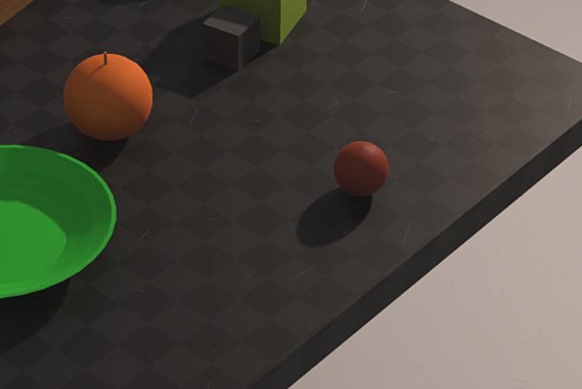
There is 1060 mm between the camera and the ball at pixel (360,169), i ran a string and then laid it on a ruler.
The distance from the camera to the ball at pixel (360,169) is 1060 mm.
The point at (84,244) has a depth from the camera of 1027 mm.
